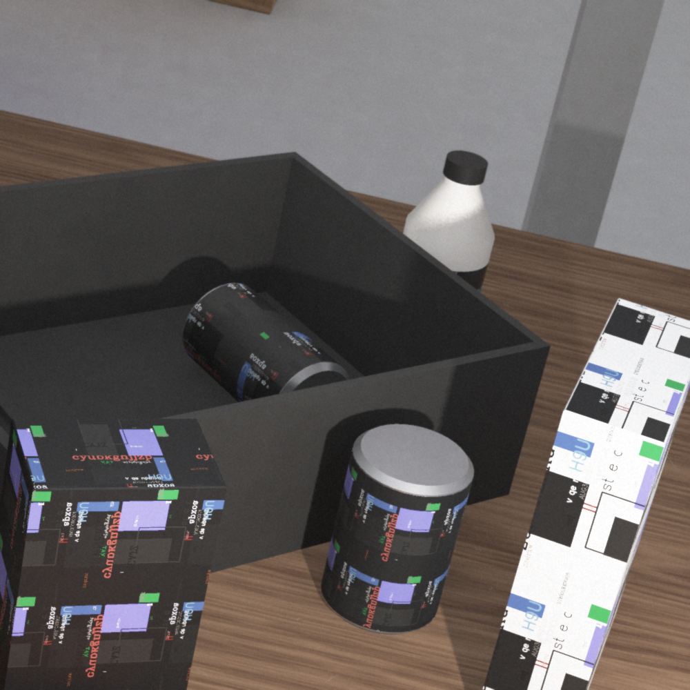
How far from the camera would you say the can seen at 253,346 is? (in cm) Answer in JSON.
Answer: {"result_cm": 137.4}
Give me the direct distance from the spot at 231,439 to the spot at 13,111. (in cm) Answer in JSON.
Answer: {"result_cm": 268.5}
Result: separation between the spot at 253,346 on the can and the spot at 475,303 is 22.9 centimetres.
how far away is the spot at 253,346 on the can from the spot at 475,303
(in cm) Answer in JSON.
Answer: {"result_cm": 22.9}
